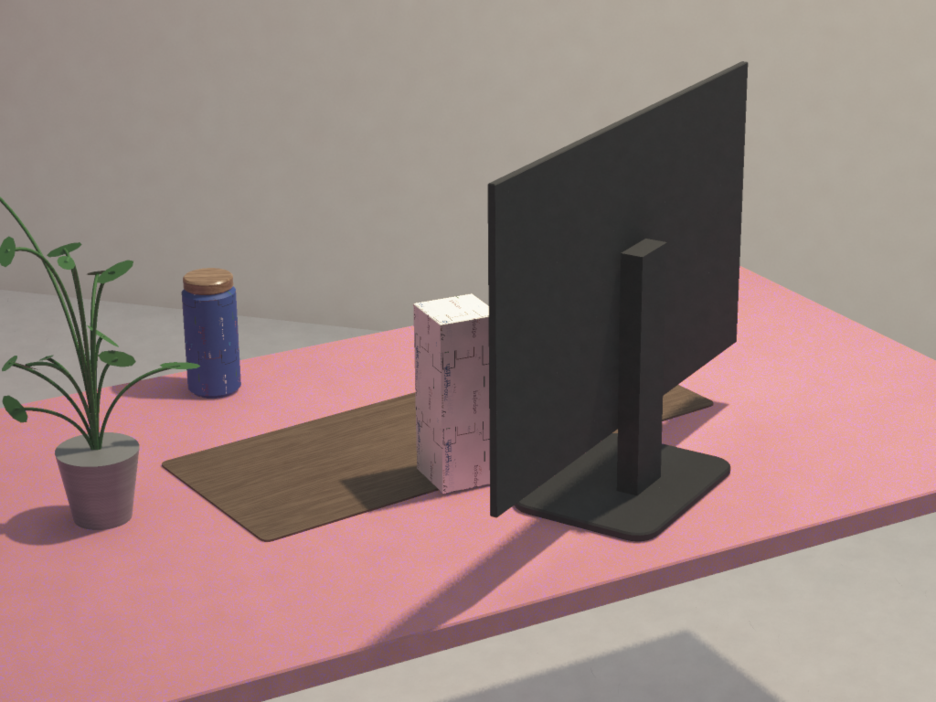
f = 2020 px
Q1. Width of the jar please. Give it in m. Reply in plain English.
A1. About 0.06 m.

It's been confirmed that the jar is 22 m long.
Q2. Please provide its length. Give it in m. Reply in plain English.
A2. Roughly 0.16 m. The 22 m figure must have the wrong number or unit.

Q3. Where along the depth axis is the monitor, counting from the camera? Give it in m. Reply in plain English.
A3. That's 2.09 m.

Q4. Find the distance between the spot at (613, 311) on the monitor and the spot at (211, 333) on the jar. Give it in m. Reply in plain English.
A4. Just about 0.56 m.

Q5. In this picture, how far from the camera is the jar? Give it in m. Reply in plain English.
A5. Depth: 2.42 m.

